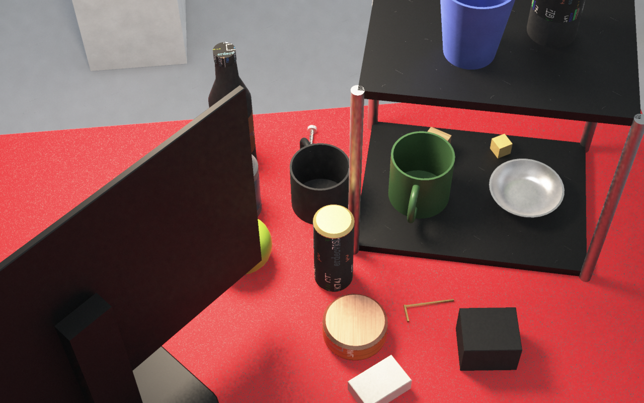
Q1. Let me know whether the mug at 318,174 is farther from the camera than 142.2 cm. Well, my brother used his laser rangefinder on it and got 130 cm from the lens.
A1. no

